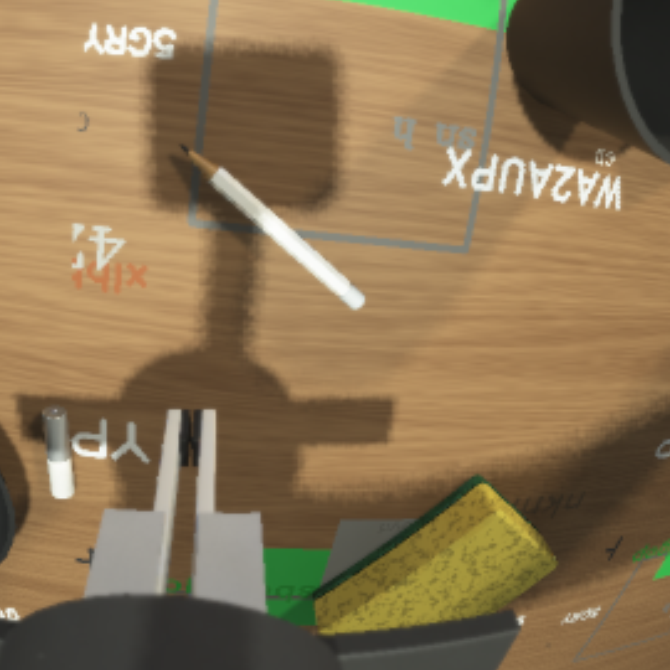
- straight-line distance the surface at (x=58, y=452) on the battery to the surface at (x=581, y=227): 0.24 m.
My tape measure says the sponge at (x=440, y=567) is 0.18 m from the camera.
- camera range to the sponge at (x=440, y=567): 0.18 m.
